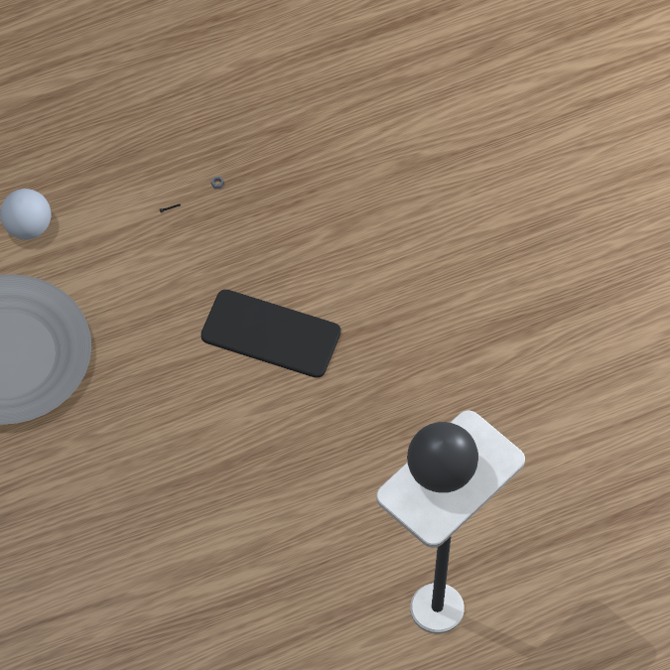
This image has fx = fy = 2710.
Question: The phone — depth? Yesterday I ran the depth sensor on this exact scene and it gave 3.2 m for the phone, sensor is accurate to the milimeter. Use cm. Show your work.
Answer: Distance ≈ 320.0 cm (from the question)
There's nothing to calculate: the depth is 320.0 cm.
